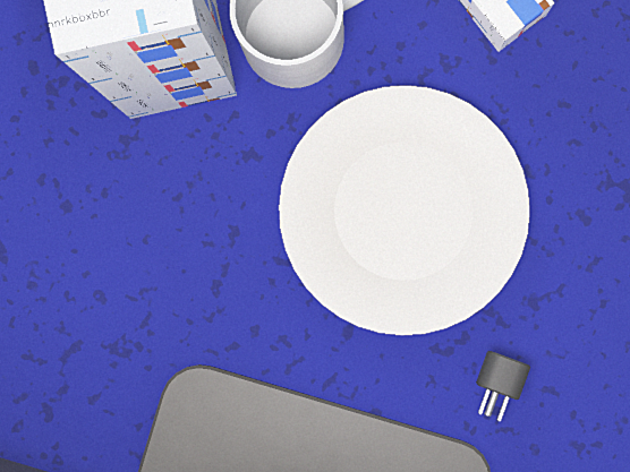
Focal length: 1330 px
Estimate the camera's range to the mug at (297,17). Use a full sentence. Measured from the camera, the mug at (297,17) is 875 millimetres away.
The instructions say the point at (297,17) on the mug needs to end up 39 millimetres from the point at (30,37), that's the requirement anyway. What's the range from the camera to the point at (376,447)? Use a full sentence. Measured from the camera, the point at (376,447) is 851 millimetres away.
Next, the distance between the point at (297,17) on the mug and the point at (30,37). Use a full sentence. Measured in 3D, the distance from the point at (297,17) on the mug to the point at (30,37) is 177 millimetres.
